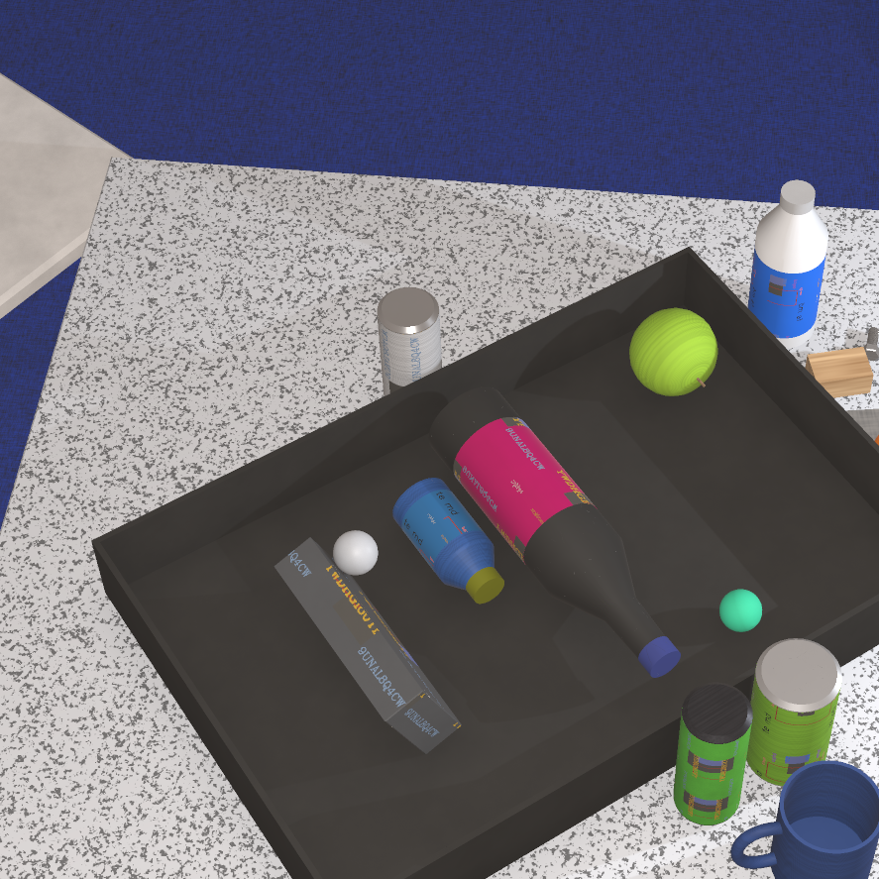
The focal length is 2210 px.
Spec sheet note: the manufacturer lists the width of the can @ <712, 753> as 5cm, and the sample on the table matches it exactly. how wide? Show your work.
Real size ≈ 5.0 cm, as given
There's nothing to calculate: the width is 5.0 cm.
